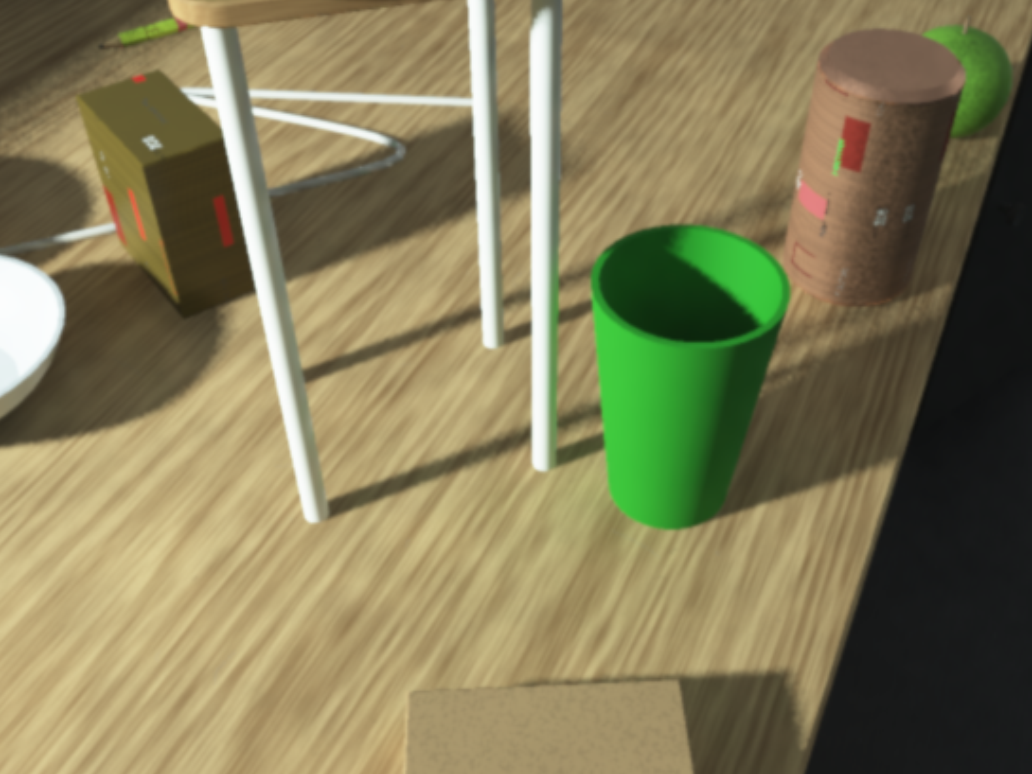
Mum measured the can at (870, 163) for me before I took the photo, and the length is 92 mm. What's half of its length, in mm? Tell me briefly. It works out to 46 mm.
